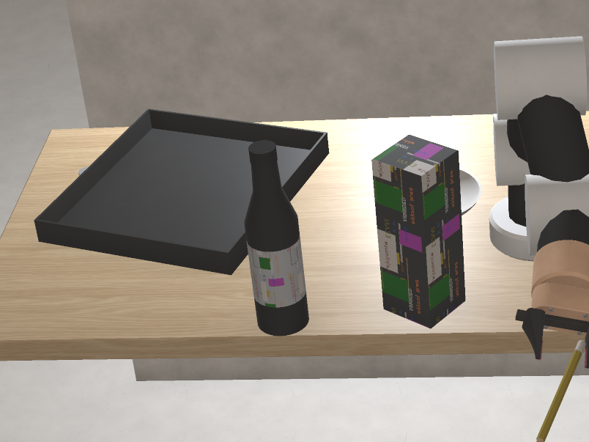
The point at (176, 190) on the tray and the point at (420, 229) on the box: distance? Looks like 0.48 m.
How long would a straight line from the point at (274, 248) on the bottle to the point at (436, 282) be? I'd say 0.19 m.
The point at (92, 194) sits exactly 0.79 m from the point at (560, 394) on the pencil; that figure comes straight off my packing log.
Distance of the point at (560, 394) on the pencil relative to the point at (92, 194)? 0.79 m
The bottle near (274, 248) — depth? The camera is 1.67 m from the bottle near (274, 248).
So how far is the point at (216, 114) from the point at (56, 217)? I get 0.48 m.
